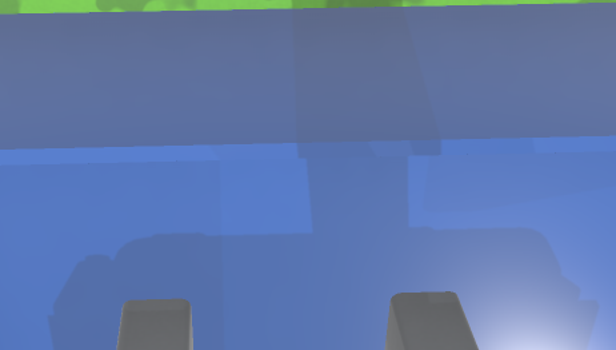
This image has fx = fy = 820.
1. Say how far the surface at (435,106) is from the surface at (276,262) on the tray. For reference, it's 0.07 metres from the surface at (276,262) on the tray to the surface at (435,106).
0.07 metres
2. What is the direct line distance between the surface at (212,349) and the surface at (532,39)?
Roughly 0.1 metres
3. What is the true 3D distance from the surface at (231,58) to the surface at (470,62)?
Roughly 0.04 metres
